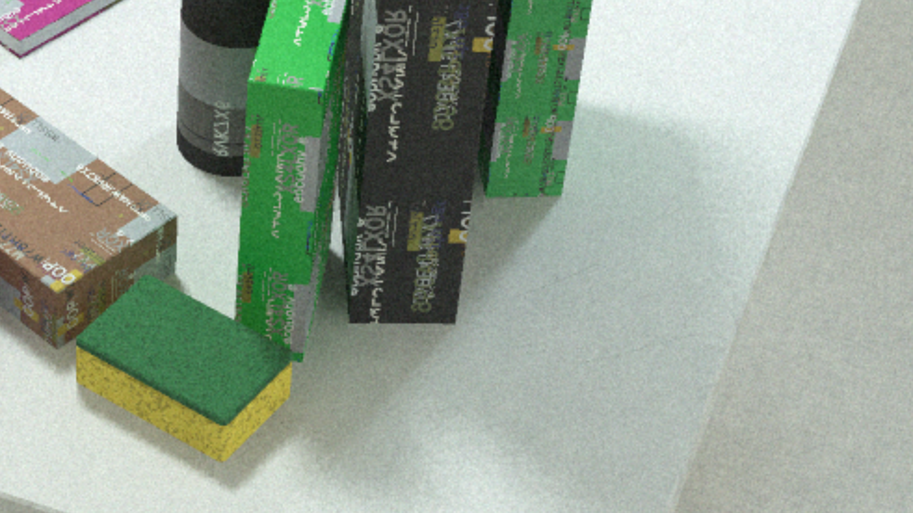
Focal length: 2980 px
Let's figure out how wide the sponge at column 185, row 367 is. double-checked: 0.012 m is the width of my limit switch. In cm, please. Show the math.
Depth ≈ 149.4 cm
Endpoints: (152, 422), (214, 310)
Size in pixels = √((214 - 152)² + (422 - 310)²) = 128 px
Physical size = depth · size in pixels / focal length = 149.4 · 128 / 2980 = 6.4 cm
